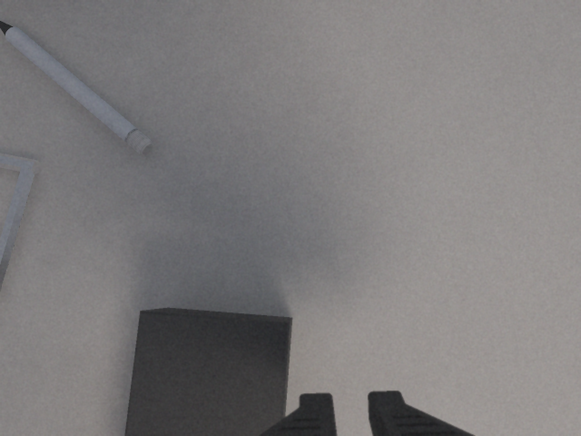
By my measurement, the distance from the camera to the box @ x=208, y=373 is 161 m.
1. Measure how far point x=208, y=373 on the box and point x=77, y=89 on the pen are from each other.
Approximately 137 mm.
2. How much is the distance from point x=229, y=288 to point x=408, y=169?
Approximately 93 mm.
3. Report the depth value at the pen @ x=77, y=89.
Approximately 209 mm.
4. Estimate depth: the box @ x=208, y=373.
That 161 m doesn't fit this picture. I'd estimate 161 mm.
